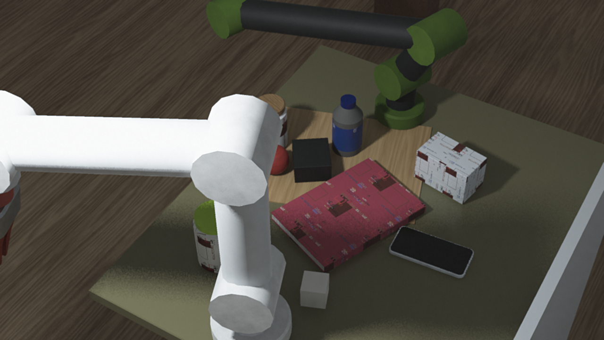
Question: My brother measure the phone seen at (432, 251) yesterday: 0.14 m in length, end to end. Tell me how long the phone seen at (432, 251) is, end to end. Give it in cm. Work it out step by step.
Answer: Physical size ≈ 14.0 cm (your figure)
No estimate is needed, so the answer is 14.0 cm.
